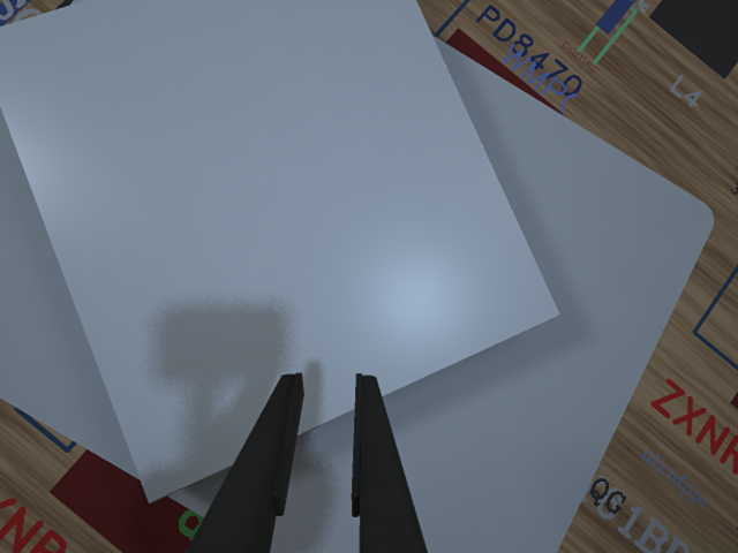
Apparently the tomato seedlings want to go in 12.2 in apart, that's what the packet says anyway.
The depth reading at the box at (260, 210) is 8.2 in.
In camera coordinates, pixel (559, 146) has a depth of 10.1 in.
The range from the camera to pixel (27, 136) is 8 in.
